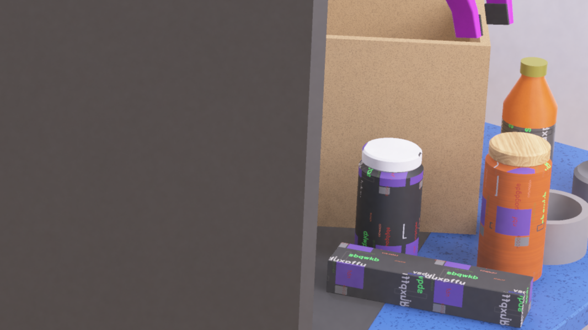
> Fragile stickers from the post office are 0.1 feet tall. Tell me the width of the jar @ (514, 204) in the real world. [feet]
0.2 feet.
